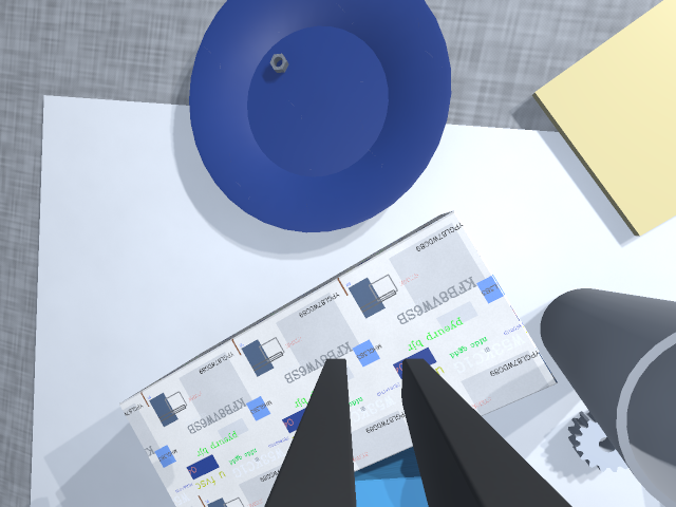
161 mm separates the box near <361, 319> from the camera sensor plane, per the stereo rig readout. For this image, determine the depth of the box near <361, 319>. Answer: 161 mm
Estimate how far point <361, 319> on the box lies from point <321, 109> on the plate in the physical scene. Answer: 143 mm
